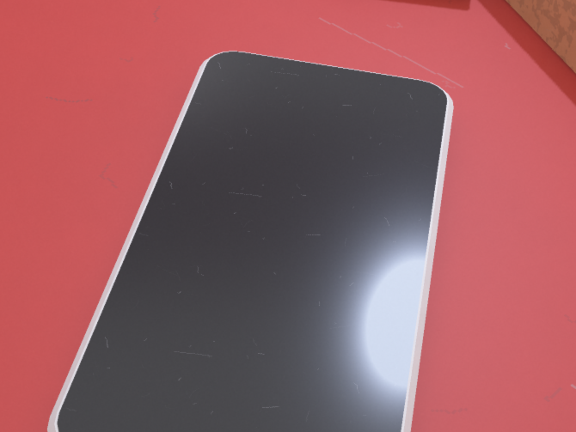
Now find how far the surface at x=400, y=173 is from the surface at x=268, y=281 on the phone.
Around 5.3 cm
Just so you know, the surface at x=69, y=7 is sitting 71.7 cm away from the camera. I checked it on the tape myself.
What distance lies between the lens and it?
71.7 cm
